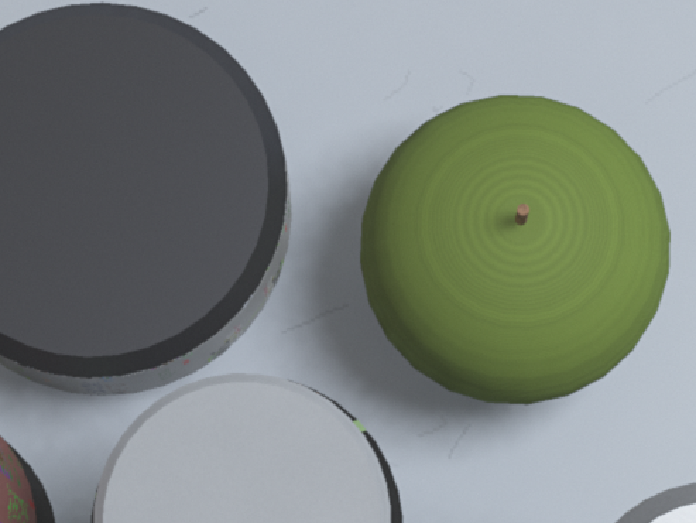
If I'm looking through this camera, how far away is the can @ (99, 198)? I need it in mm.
611 millimeters

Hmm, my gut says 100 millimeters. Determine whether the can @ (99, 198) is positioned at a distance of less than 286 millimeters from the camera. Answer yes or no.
no

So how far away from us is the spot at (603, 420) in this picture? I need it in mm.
635 millimeters

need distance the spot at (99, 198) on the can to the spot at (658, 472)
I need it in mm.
141 millimeters

